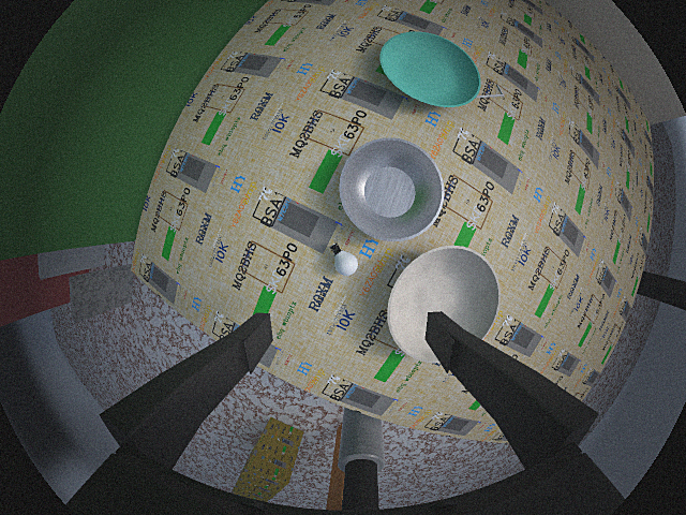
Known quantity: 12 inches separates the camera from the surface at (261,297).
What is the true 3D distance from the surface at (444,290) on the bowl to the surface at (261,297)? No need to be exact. Approximately 10 inches.
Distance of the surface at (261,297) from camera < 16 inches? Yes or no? Yes.
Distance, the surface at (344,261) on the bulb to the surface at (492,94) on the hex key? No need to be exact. Approximately 13 inches.
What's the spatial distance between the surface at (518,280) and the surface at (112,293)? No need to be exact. Approximately 85 inches.
